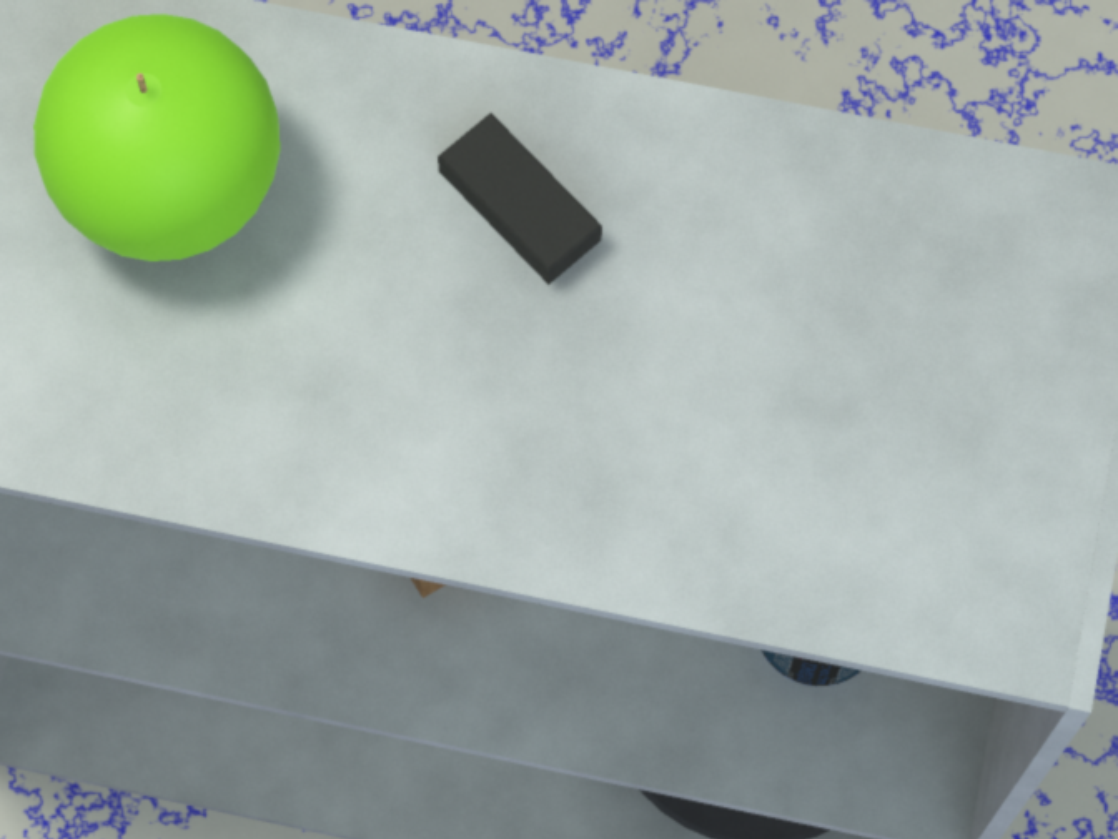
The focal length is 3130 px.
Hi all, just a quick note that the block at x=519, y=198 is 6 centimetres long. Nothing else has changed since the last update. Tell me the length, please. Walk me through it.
Actual size ≈ 6.0 cm, as given
There's nothing to calculate: the length is 6.0 cm.
